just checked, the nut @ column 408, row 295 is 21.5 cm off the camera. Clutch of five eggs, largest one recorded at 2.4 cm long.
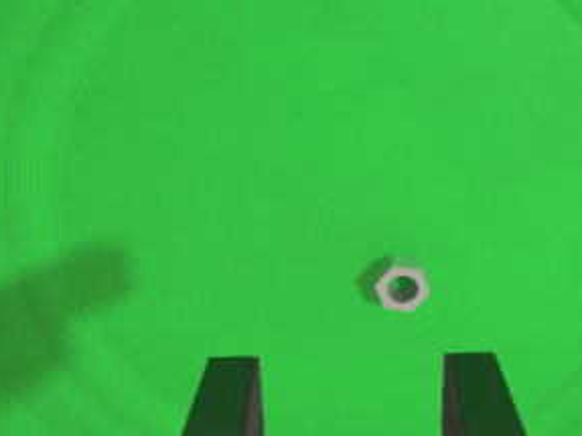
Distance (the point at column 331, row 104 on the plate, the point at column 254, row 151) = 2.2 cm
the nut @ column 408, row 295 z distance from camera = 21.5 cm
